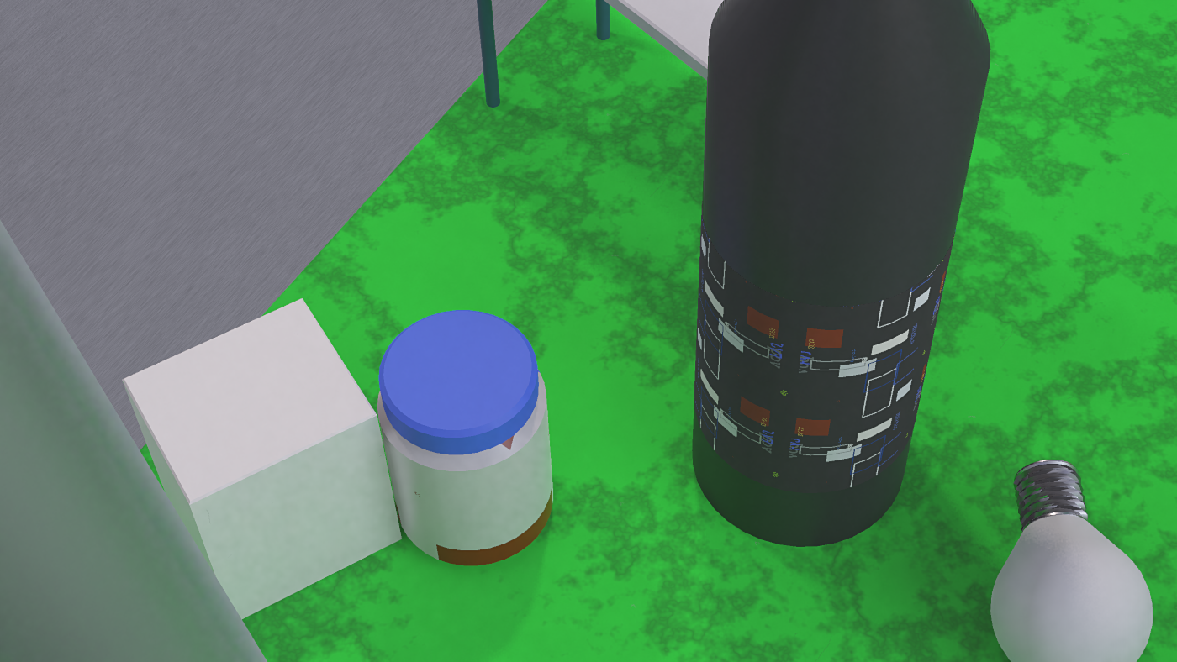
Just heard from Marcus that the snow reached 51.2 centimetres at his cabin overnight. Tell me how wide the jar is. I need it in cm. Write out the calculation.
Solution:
Distance ~ 67.6 cm
Edge pixels: (383, 443), (548, 431)
Apparent size = sqrt((548 - 383)**2 + (443 - 431)**2) = 165 px
Focal length ~ 1810 px
Physical size = distance * apparent size / focal length = 67.6 * 165 / 1810 = 6.2 cm
